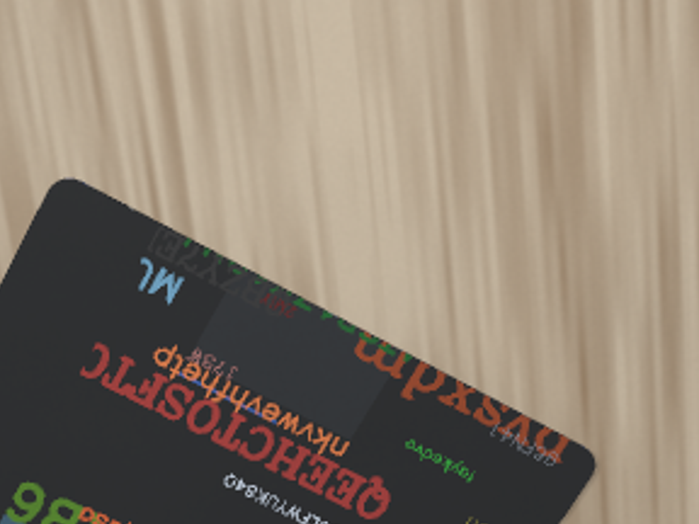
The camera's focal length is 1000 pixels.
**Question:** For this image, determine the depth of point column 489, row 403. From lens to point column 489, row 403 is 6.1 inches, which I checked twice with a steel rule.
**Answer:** 6.1 inches

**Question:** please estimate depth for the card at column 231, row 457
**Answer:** 5.9 inches

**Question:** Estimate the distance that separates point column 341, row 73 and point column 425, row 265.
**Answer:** 1.2 inches

